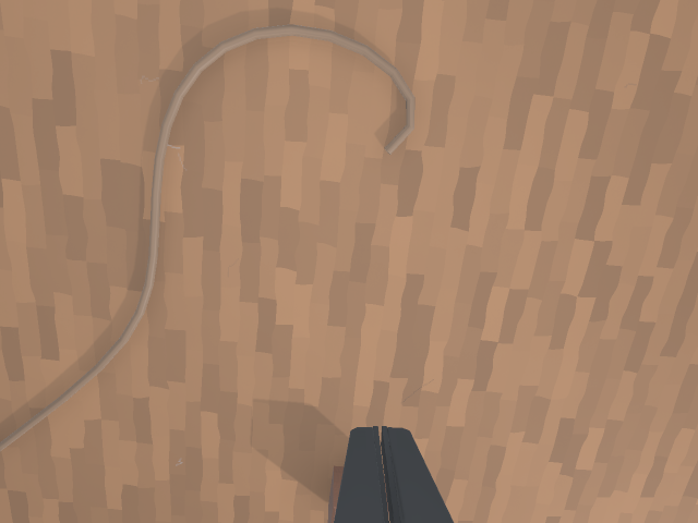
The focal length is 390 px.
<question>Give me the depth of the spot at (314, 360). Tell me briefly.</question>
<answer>Roughly 8.8 inches.</answer>
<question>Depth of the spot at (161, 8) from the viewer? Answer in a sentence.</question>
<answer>The depth is 6.9 inches.</answer>
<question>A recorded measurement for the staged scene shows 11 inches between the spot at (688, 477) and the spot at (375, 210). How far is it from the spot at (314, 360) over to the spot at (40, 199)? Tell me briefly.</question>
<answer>6.6 inches</answer>
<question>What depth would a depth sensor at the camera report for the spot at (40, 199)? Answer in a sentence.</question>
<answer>That's 7.9 inches.</answer>
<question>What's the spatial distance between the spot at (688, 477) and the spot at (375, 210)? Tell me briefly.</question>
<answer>According to the information above, 11 inches.</answer>
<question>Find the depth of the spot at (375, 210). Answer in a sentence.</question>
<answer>It's 8.1 inches away.</answer>
